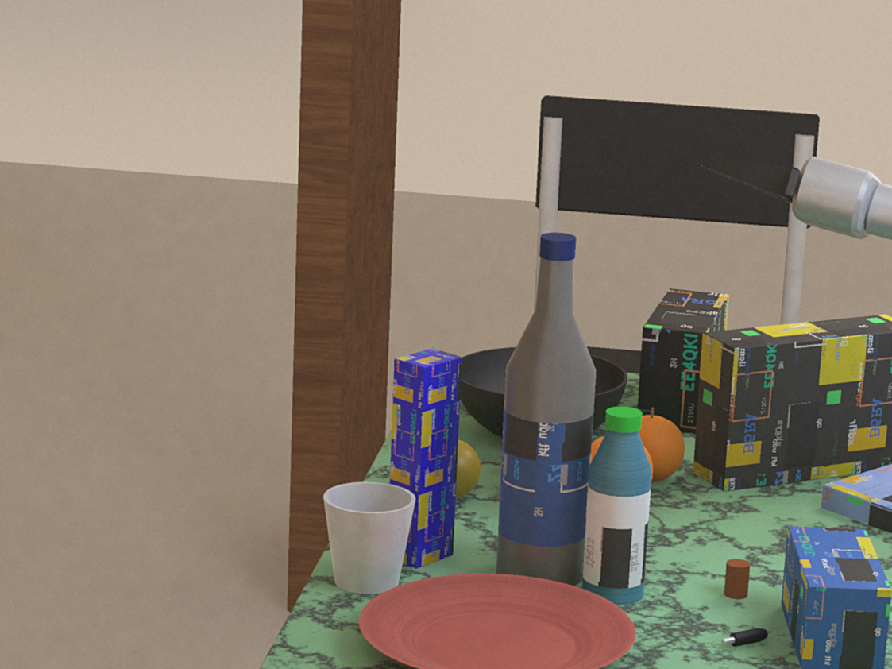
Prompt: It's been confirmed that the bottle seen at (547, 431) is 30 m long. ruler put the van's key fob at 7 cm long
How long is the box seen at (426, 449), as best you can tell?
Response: Roughly 19 cm at its longest.

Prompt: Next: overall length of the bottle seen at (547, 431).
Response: That 30 m doesn't fit this picture. I'd estimate 30 cm.

